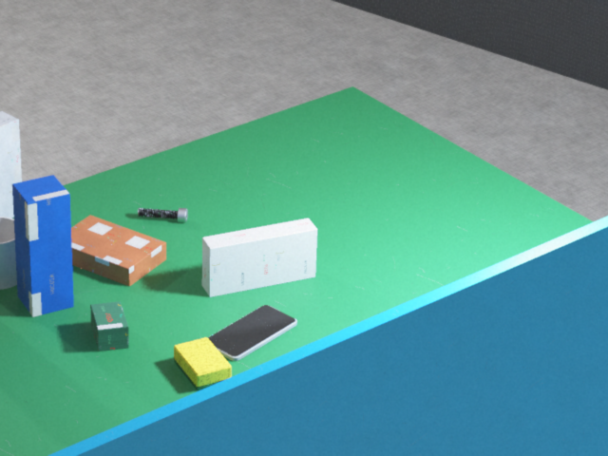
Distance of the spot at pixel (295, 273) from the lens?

The spot at pixel (295, 273) sits about 10.7ft away.

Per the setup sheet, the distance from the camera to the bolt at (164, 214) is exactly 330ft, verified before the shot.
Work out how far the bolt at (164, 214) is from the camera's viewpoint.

That 330ft doesn't fit this picture. I'd estimate 11.2ft.

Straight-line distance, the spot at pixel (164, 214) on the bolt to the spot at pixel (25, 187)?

Around 1.2ft, point to point.

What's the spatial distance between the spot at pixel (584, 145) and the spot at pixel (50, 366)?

Somewhere around 7.8ft.

